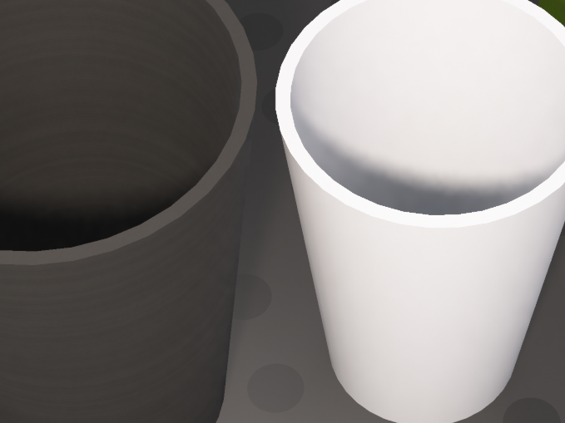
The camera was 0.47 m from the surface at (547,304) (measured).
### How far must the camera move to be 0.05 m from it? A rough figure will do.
0.42 m

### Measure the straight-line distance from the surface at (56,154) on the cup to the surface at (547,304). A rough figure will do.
~0.13 m

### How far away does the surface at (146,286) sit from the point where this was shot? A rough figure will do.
~0.36 m

